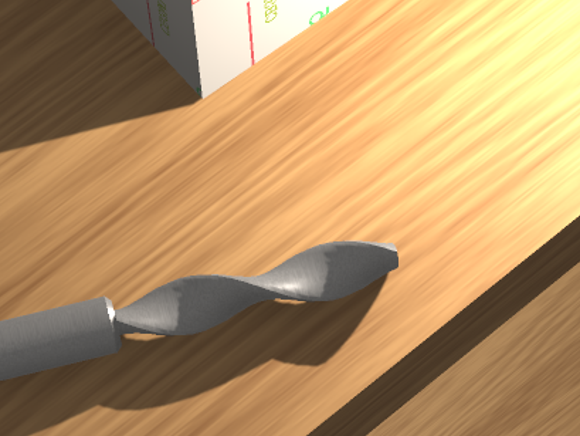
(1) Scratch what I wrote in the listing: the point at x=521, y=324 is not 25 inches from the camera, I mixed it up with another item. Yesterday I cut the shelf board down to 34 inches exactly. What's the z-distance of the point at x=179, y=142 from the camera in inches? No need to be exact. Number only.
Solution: 17
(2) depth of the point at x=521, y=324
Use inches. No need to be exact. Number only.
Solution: 30
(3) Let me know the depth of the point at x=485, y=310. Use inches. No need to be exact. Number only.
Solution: 16
